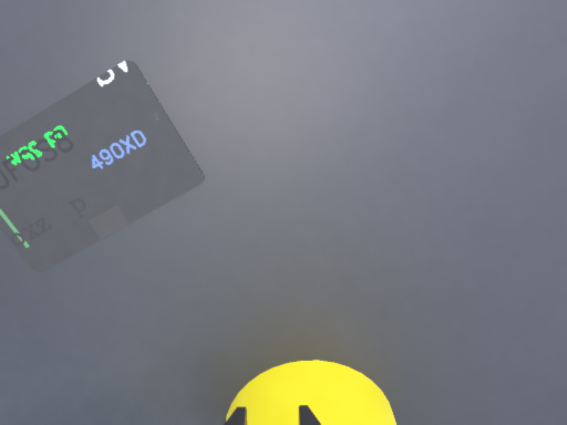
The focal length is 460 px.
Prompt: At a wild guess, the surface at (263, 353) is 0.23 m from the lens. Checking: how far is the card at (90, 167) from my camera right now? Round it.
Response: 0.18 m

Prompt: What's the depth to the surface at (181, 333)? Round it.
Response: 0.21 m

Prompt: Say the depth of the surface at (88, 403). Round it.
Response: 0.22 m

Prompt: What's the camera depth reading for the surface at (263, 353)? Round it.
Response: 0.21 m

